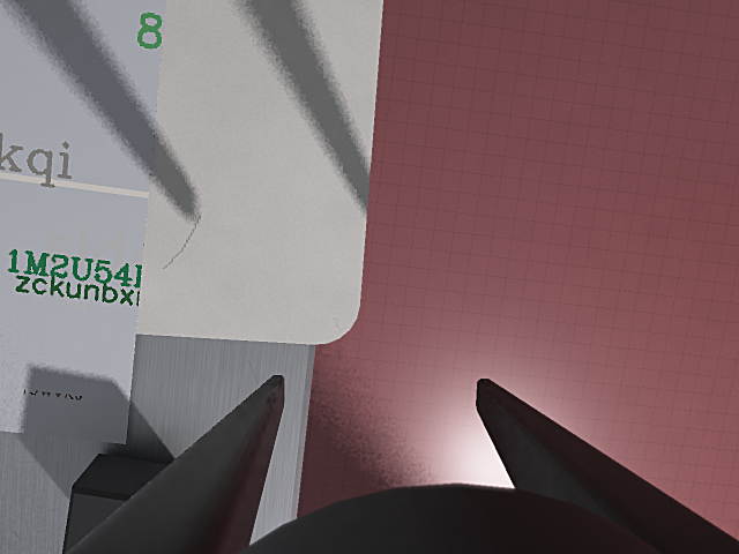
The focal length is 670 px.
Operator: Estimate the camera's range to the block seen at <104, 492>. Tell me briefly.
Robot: 7.3 in.
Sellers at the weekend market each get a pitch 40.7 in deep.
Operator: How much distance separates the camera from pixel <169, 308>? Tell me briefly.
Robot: 8 in, roughly.
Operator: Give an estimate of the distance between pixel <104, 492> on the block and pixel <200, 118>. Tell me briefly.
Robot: I'd say 4.3 in.
